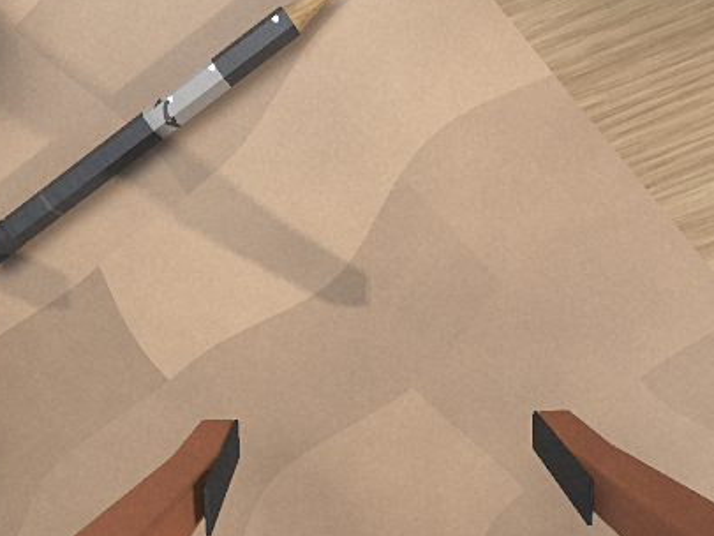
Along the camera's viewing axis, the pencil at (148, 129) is 18 centimeters out.
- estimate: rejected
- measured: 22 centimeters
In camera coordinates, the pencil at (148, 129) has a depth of 22 centimeters.
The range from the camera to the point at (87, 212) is 23.6 centimeters.
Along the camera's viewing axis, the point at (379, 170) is 23.4 centimeters out.
